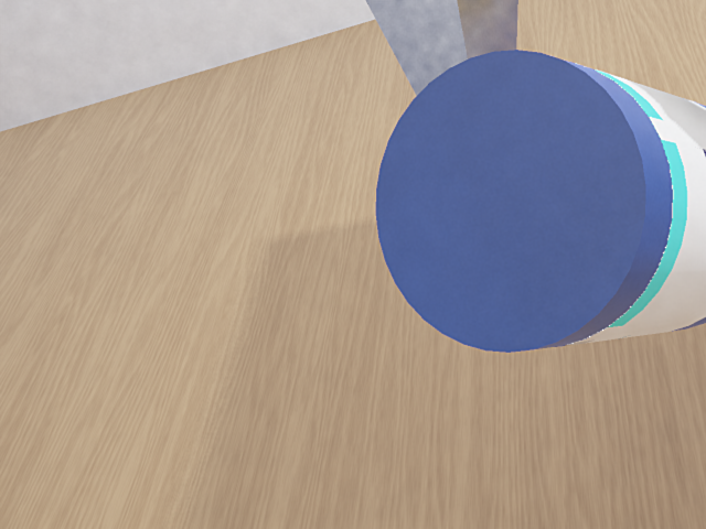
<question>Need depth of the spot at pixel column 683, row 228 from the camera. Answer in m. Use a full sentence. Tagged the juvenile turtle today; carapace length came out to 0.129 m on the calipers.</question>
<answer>The distance between the lens and the spot at pixel column 683, row 228 is 0.254 m.</answer>
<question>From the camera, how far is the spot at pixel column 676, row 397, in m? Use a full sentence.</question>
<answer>The camera is separated from the spot at pixel column 676, row 397 by 1.828 m.</answer>
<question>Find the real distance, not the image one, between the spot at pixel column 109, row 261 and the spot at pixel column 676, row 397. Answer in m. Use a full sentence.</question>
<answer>The straight-line distance between the spot at pixel column 109, row 261 and the spot at pixel column 676, row 397 is 1.406 m.</answer>
